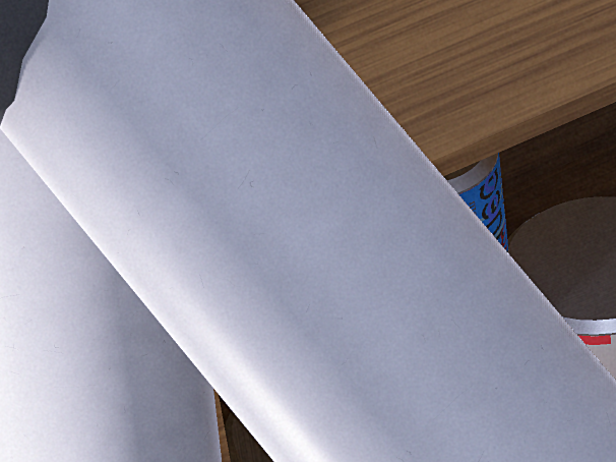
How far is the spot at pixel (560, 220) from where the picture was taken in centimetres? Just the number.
145.5
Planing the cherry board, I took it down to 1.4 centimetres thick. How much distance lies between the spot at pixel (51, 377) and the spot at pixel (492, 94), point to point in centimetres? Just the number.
33.5
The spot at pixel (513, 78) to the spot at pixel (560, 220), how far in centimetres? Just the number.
20.2
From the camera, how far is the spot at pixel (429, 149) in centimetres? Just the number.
123.7
